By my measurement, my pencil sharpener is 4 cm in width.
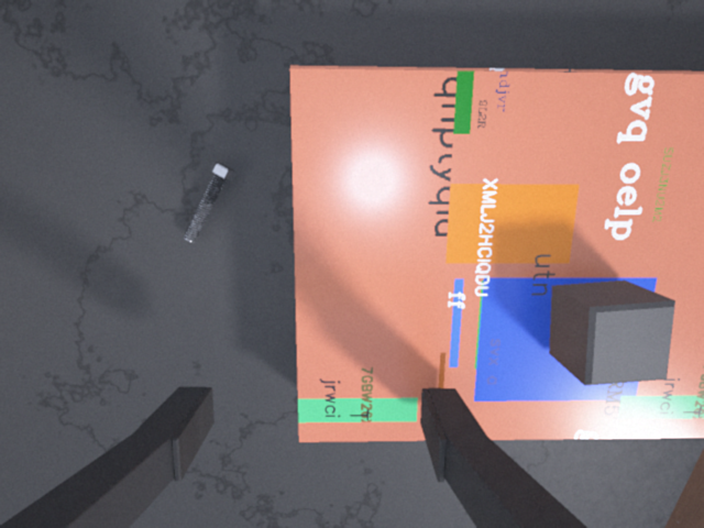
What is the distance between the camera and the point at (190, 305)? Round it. About 17 cm.
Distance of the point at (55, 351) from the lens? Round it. About 17 cm.
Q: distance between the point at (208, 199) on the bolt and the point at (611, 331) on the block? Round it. About 14 cm.
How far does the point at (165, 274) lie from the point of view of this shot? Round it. About 16 cm.
